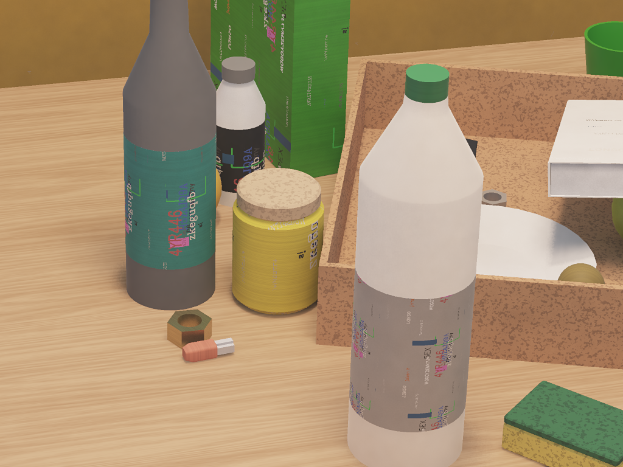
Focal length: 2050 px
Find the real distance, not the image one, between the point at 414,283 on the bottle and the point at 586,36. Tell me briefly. About 2.2 ft, straight-line.
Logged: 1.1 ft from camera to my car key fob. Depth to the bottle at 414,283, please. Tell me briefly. Depth: 4.8 ft.
